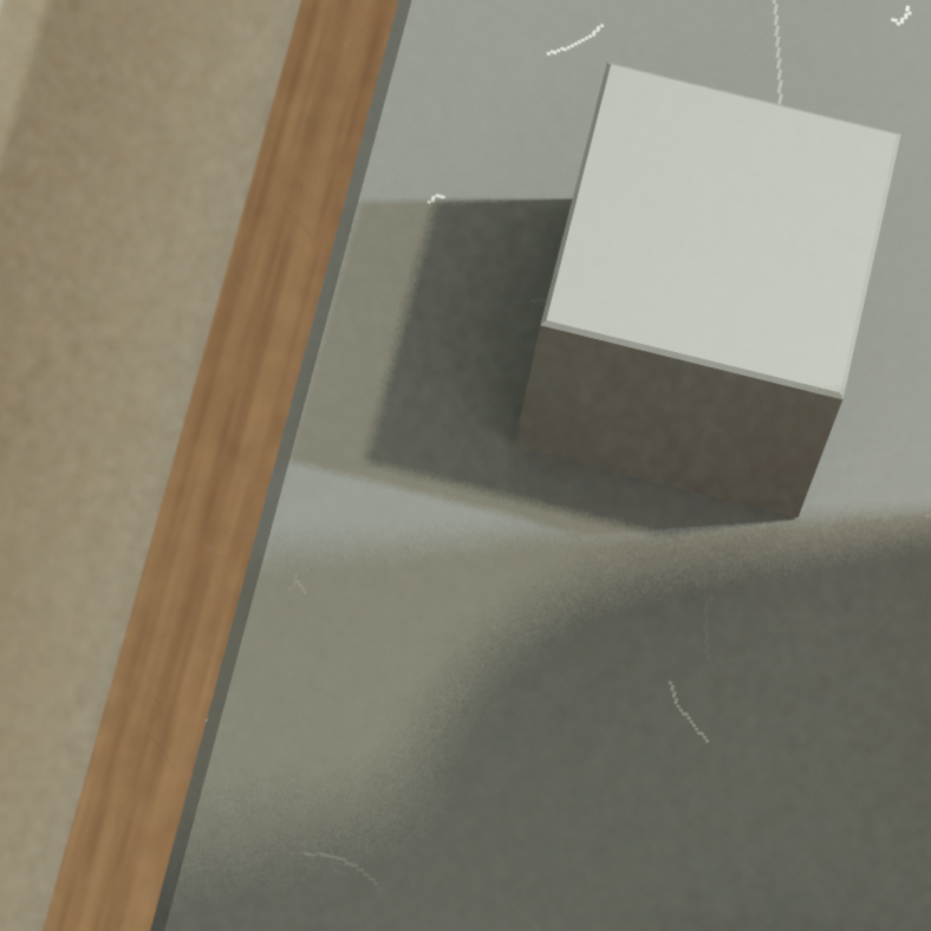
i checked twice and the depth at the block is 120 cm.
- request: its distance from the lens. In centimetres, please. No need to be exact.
120 cm
